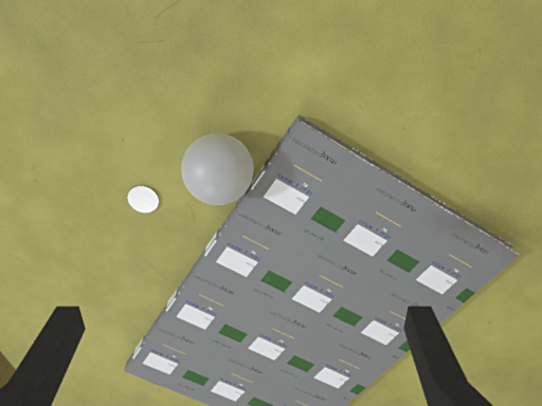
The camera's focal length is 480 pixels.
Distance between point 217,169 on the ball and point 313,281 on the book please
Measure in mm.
116 millimeters
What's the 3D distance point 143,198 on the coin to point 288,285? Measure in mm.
112 millimeters
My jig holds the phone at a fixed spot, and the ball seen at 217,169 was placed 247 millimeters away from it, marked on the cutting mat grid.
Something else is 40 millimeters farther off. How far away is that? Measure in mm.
287 millimeters
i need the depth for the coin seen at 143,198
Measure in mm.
299 millimeters
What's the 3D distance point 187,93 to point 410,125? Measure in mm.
126 millimeters
